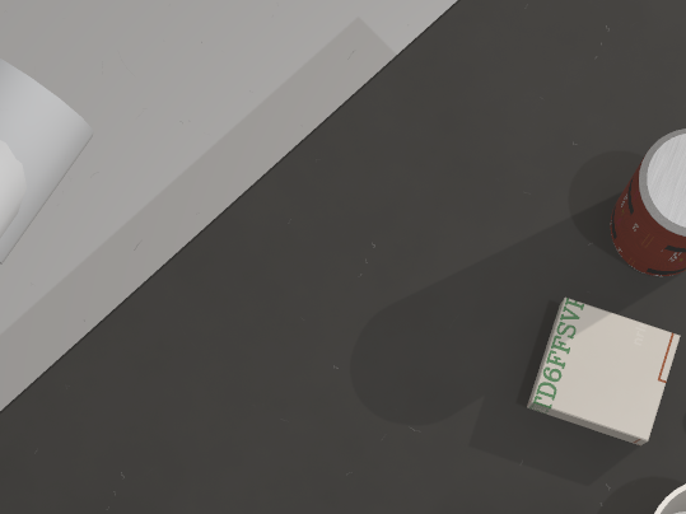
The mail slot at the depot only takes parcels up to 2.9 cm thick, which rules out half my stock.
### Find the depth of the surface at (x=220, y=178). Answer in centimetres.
188.5

